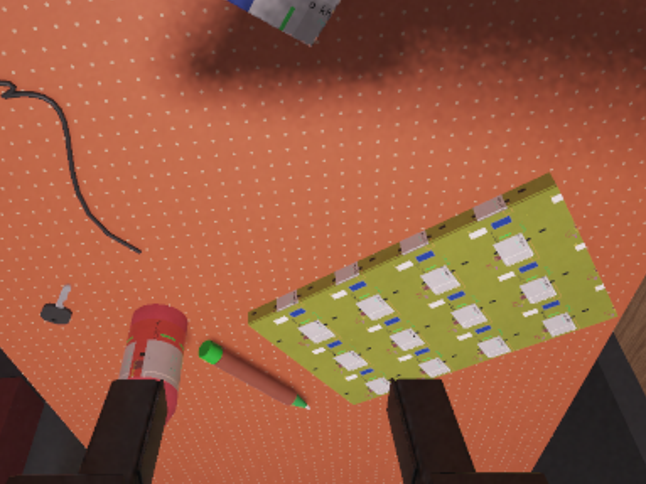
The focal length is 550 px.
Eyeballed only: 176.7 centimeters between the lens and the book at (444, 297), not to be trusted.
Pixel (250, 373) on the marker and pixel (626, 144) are 33.8 centimeters apart.
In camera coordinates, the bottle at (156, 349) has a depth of 40.6 centimeters.
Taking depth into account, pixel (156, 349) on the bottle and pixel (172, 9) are 24.5 centimeters apart.
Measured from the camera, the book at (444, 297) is 42.8 centimeters away.
